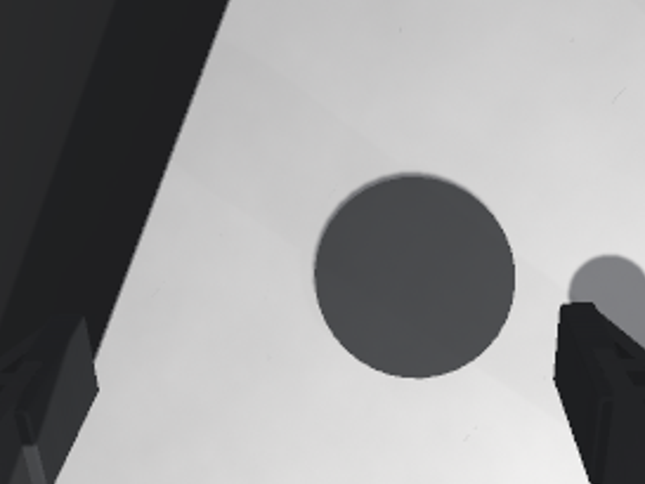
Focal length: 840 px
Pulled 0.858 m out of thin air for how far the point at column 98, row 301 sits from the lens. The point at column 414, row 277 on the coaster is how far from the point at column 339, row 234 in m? 0.043 m
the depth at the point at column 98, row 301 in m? 0.971 m
